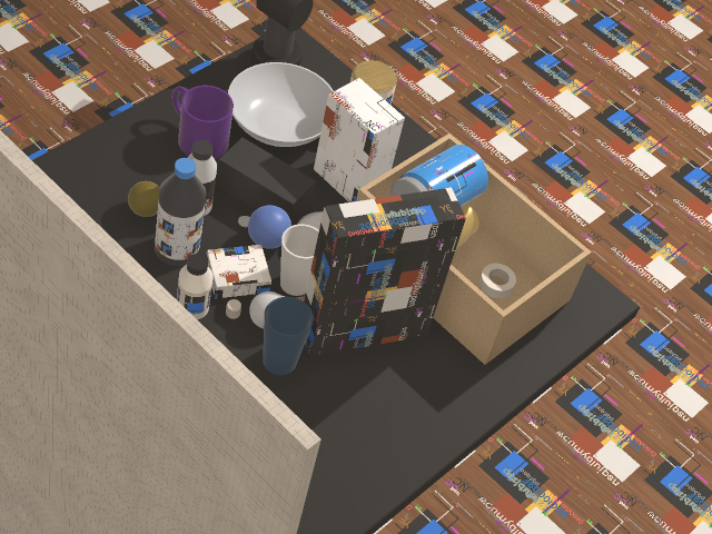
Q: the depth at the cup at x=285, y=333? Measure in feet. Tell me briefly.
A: Somewhere near 7 feet.
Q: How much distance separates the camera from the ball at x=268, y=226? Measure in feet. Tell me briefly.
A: The camera is 7.3 feet from the ball at x=268, y=226.
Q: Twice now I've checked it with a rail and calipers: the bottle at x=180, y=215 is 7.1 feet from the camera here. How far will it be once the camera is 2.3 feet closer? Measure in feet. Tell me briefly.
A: It works out to 4.8 feet.
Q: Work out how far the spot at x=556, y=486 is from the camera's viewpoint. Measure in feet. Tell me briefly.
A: 9.6 feet.
